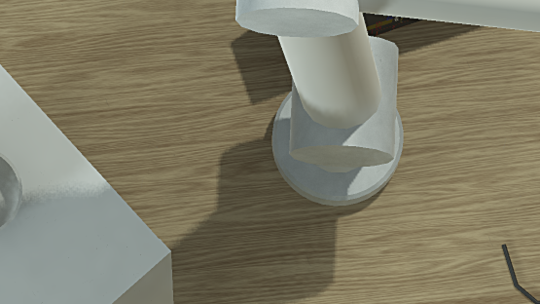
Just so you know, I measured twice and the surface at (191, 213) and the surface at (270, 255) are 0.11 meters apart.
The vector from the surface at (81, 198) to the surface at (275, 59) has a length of 0.56 meters.
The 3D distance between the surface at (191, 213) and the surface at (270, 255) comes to 0.11 meters.
